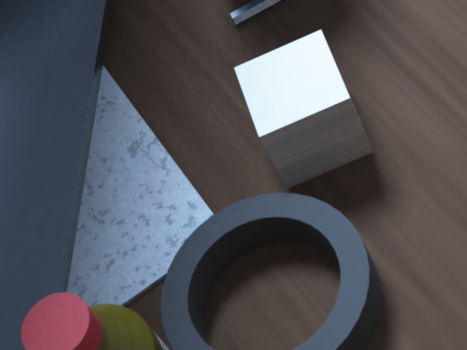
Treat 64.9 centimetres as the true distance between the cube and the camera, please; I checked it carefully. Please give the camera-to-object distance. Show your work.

Distance = 64.9 cm, as given
So the depth is 64.9 cm.
